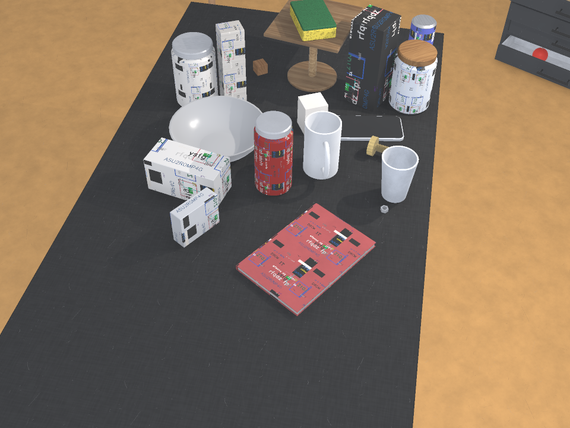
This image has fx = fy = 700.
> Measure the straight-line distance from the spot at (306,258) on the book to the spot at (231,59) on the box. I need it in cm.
45.9 centimetres
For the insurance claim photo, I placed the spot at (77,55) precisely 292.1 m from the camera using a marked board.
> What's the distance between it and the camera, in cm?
It looks closer to 292.1 centimetres, so I'd double-check that 292.1 m.
